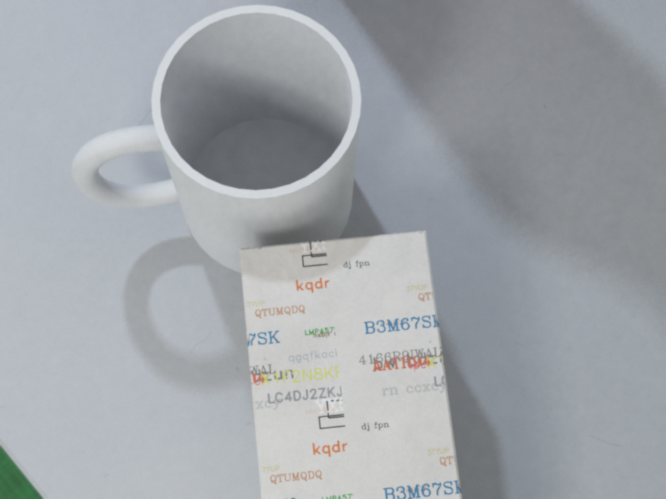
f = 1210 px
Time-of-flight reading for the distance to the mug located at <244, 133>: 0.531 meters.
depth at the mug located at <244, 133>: 0.531 meters.
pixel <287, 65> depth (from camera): 0.477 meters.
